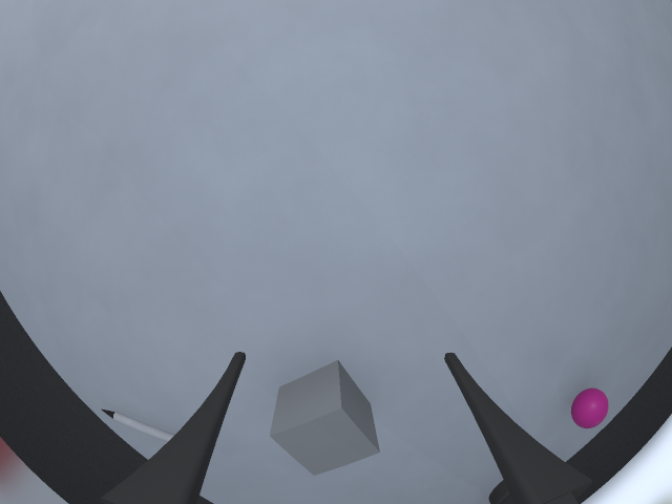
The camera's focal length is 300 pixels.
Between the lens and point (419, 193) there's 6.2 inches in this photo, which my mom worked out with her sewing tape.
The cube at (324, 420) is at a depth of 5.4 inches.
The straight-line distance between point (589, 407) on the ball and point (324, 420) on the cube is 9.4 inches.
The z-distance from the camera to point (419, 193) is 6.2 inches.
